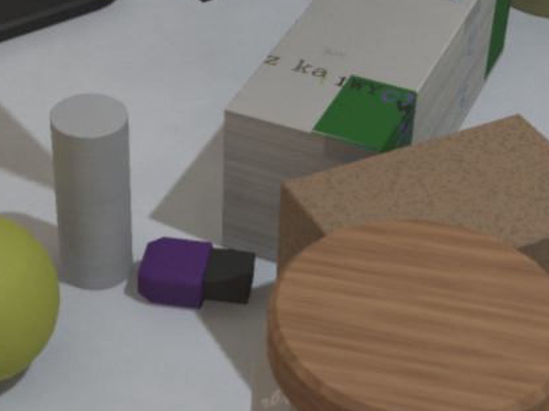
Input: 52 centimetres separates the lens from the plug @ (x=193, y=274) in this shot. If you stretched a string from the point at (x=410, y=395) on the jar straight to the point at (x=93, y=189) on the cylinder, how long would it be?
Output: It comes to 21.9 centimetres.
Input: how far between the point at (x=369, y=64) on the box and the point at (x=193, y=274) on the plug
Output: I get 10 centimetres.
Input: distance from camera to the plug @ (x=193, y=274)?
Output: That's 52 centimetres.
